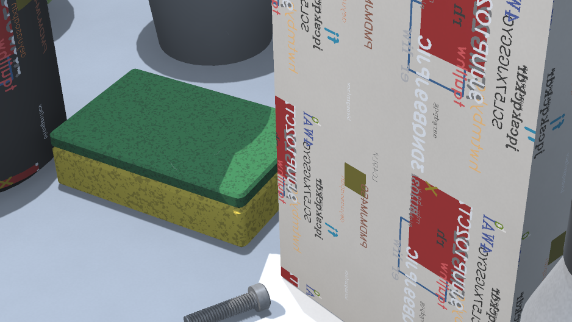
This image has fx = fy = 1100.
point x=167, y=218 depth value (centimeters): 41
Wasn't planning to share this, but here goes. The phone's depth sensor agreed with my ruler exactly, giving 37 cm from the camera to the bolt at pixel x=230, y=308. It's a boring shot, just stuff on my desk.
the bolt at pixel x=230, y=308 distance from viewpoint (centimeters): 37
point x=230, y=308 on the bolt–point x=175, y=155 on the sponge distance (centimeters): 7
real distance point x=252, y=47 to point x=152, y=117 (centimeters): 10
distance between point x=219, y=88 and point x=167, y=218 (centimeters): 10
